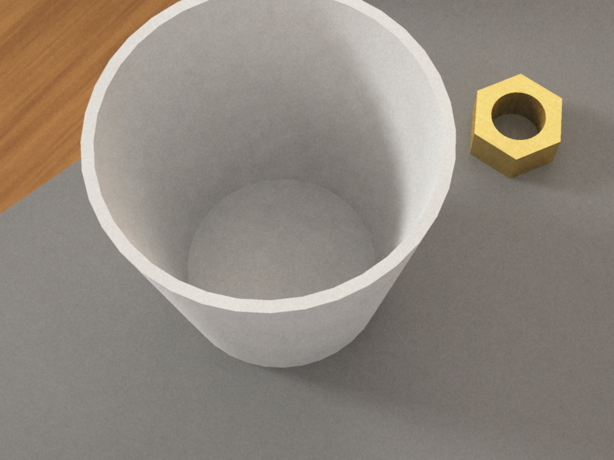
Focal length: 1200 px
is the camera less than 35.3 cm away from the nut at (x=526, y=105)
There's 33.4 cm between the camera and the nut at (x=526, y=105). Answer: Yes
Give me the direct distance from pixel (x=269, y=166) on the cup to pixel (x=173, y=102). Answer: Straight line: 4.7 cm.
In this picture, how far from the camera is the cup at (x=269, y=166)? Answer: It's 32.4 cm away.
